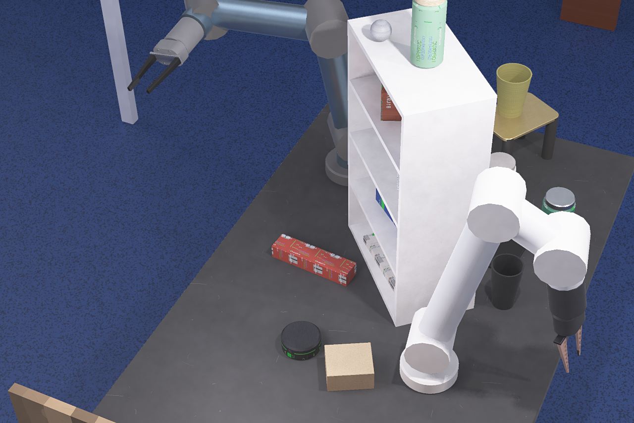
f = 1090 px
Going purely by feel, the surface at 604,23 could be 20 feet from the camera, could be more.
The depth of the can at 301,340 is 7.5 feet.
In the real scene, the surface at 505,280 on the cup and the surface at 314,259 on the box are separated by 1.4 feet, point to point.
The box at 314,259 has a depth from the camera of 8.1 feet.
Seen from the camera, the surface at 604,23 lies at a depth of 15 feet.
